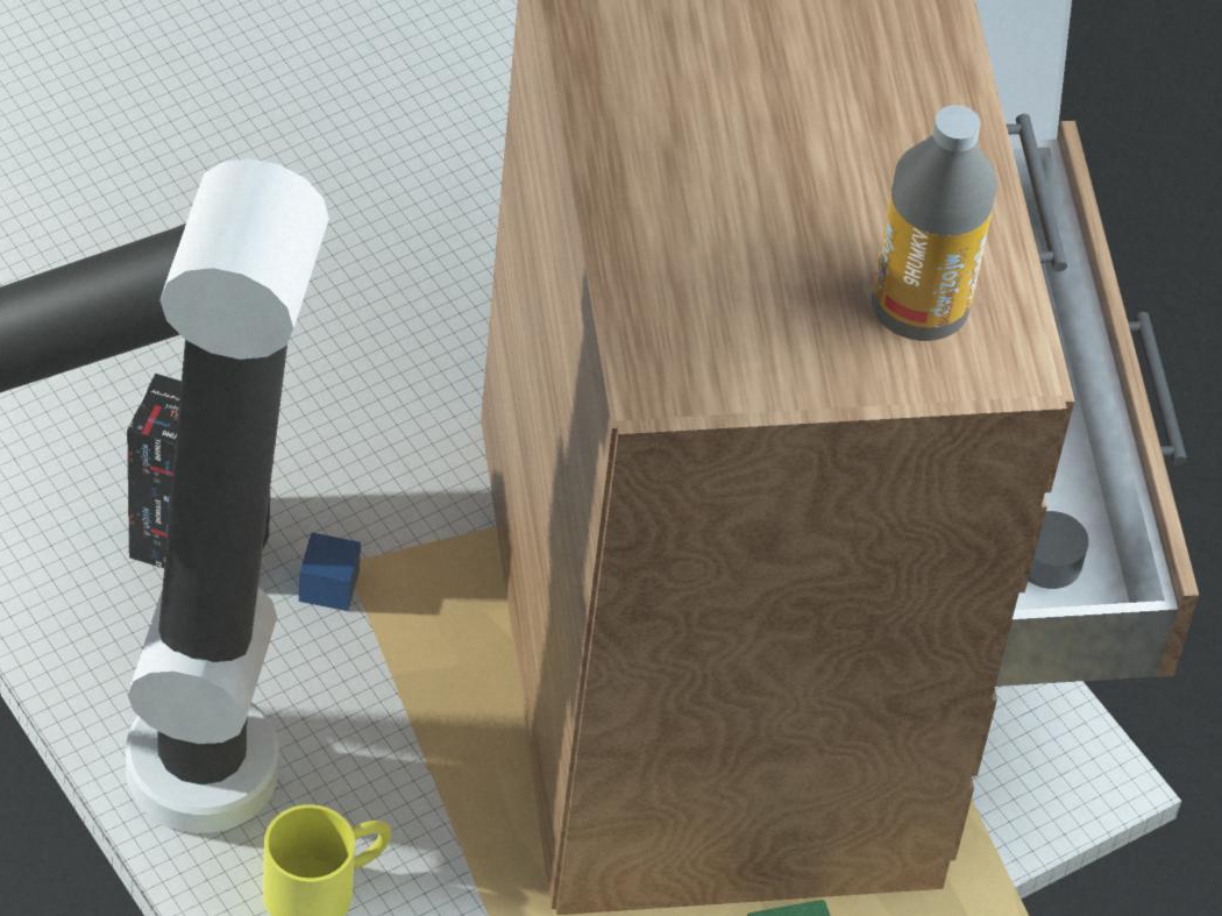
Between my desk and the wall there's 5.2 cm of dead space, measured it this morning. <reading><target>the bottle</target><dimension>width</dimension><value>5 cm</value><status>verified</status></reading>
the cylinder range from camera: 247 cm
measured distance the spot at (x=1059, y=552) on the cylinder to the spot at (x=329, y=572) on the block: 46 cm
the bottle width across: 5 cm
